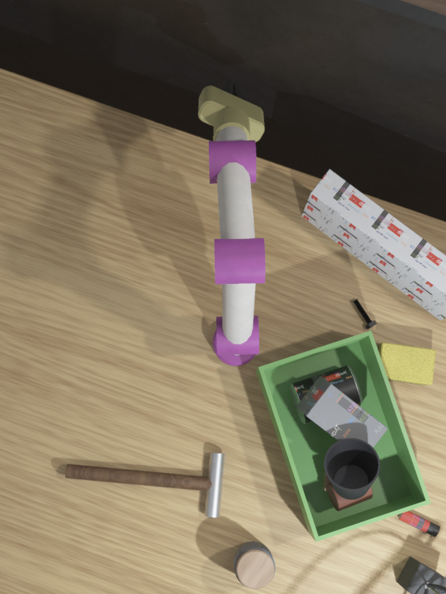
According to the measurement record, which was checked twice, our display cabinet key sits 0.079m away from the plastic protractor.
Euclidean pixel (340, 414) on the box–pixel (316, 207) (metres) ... 0.4
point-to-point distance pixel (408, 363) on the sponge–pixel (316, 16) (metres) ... 0.6
